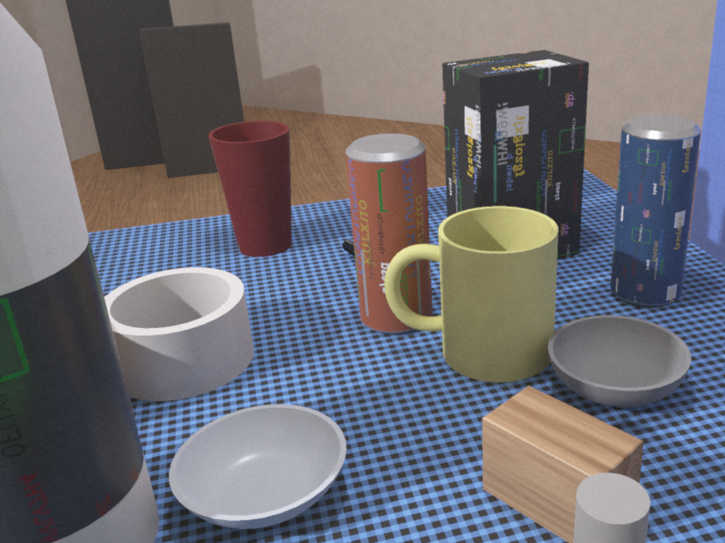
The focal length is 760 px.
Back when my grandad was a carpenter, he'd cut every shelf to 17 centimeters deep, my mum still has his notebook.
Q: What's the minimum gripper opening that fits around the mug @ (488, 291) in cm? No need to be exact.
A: 11 centimeters.
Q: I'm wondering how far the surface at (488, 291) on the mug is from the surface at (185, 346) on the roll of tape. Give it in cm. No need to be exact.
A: 19 centimeters.
